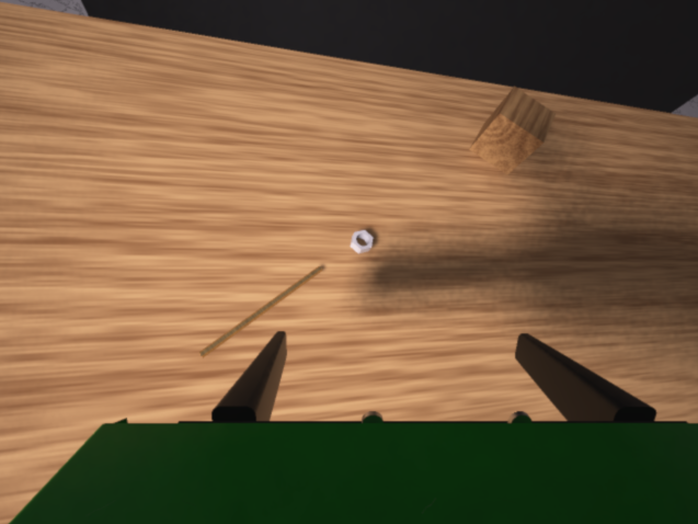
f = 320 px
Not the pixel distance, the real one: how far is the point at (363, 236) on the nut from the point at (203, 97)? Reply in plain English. Straight line: 6 inches.
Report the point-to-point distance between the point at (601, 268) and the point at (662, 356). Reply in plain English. Estimated: 3 inches.
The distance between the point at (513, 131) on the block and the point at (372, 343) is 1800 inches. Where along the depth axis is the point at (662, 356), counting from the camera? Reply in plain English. Estimated at 9.4 inches.
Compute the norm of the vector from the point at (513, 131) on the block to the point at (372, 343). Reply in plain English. That 1800 inches doesn't fit this picture. I'd estimate 7.5 inches.
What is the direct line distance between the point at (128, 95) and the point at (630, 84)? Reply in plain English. Just about 37.5 inches.
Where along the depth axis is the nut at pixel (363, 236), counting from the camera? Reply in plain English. Its depth is about 8.3 inches.
